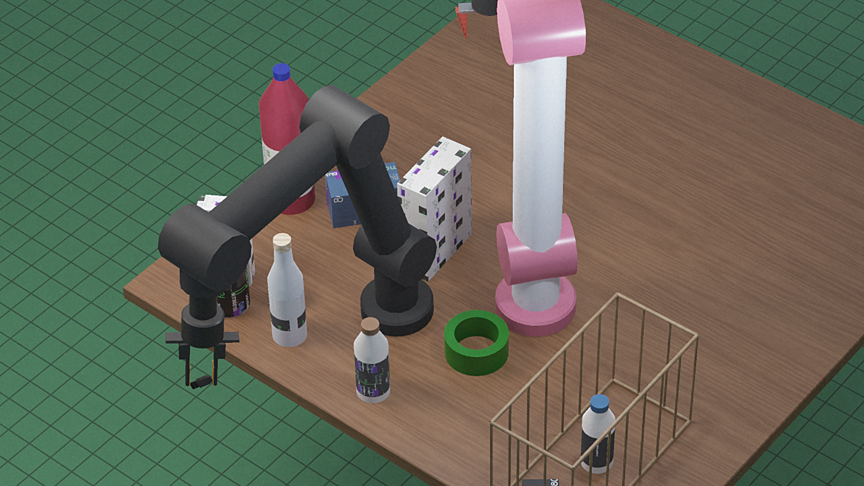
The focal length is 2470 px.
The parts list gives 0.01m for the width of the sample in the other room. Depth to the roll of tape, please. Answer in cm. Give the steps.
Real span ≈ 10.8 cm
Endpoints: (444, 343), (508, 343)
Span in pixels = 508 - 444 = 64 px
Distance from the camera = focal length * real span / span in pixels = 2470 * 10.8 / 64 = 416.8 cm
